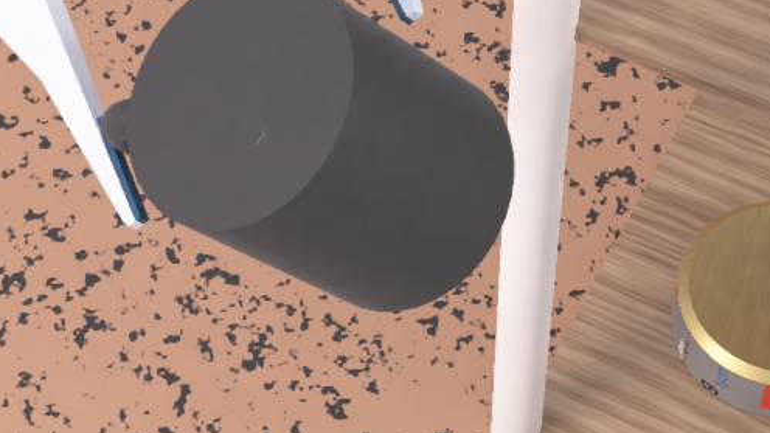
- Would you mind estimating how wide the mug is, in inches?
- I'd estimate 2.6 inches.
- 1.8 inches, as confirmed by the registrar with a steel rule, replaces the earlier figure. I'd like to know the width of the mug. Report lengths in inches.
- From what you told me, 1.8 inches.
